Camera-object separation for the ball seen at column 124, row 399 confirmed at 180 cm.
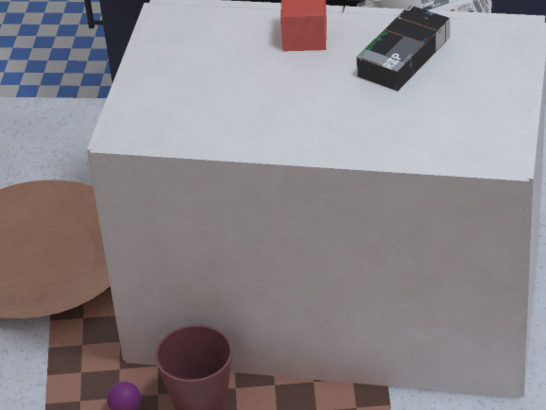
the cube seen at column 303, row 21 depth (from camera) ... 176 cm
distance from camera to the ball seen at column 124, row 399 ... 180 cm
